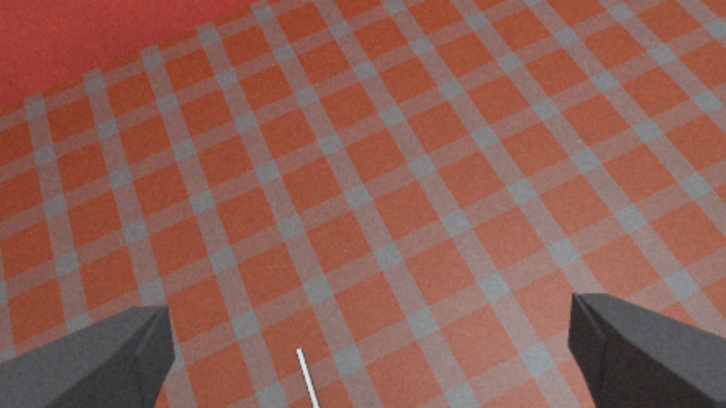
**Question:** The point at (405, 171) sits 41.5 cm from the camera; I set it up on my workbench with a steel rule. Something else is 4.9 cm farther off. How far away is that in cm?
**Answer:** 46.4 cm

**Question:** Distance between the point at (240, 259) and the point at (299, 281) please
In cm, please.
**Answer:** 4.3 cm

